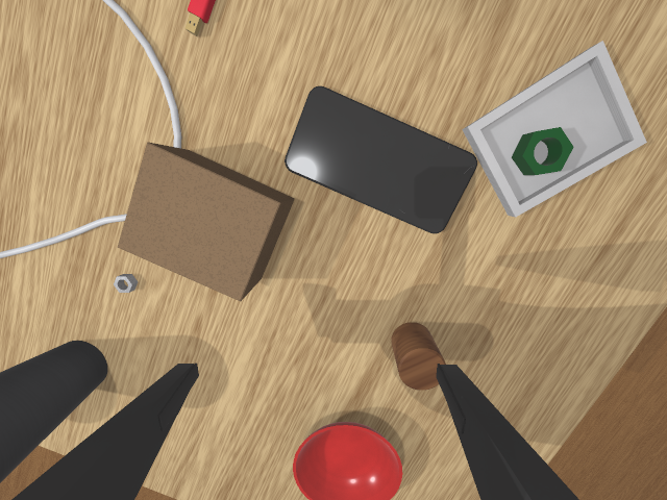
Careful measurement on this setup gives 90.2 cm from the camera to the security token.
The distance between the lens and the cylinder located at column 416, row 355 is 24.2 cm.
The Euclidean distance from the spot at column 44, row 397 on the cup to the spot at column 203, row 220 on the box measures 20.2 cm.
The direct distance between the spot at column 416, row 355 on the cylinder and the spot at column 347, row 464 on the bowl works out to 17.2 cm.
